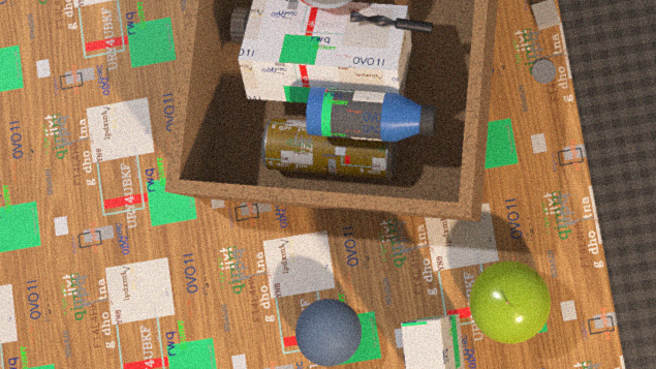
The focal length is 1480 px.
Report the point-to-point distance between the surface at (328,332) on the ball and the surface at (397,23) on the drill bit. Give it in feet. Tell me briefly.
About 1 foot, straight-line.

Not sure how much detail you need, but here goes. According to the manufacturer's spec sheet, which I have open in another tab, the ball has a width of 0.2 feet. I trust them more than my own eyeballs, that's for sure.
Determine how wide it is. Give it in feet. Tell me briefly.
You said it's 0.2 feet.

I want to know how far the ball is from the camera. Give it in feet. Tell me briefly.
4.5 feet from the camera.

